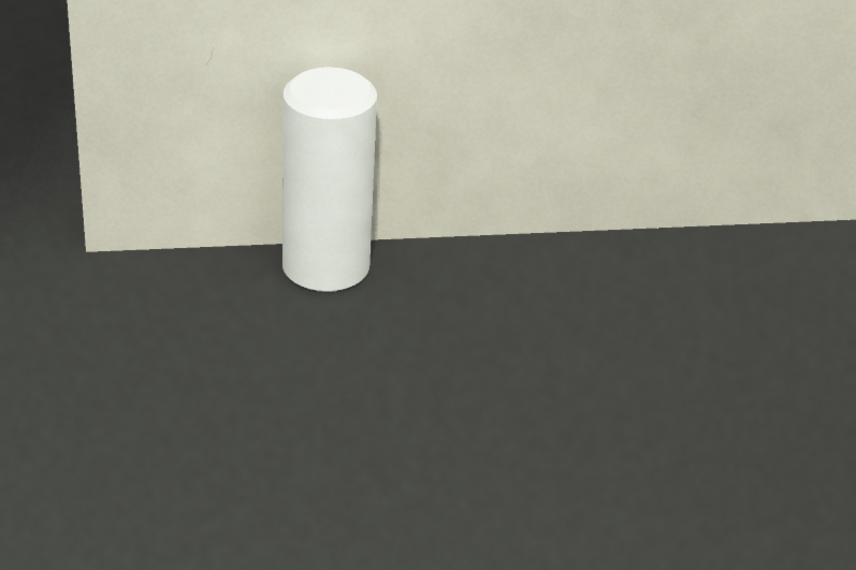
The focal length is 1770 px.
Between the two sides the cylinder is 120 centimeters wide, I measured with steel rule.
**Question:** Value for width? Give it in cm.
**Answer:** That 120 centimeters doesn't fit this picture. I'd estimate 1.8 centimeters.

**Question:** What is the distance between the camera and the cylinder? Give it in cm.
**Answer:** approximately 34.2 centimeters

